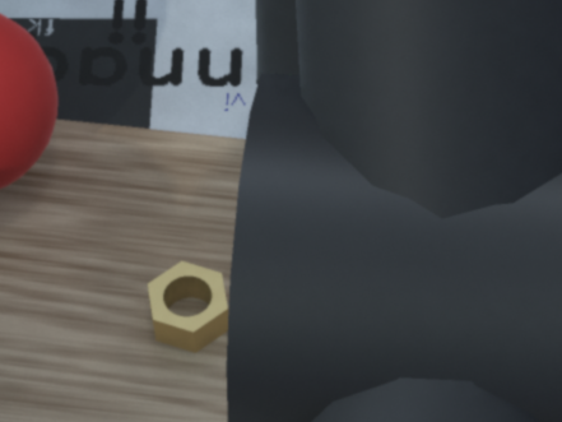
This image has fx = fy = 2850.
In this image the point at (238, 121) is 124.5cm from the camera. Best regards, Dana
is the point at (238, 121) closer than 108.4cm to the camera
no

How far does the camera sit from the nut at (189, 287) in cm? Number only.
118.6

